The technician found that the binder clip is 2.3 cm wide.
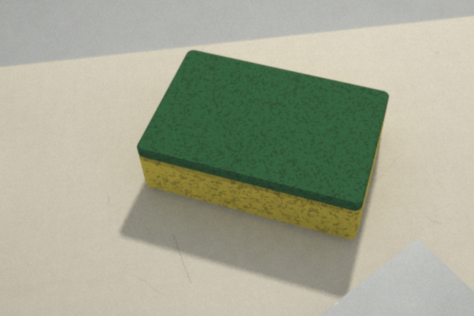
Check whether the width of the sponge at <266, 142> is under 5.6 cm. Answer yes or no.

no

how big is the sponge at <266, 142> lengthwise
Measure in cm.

Around 10.5 cm long.

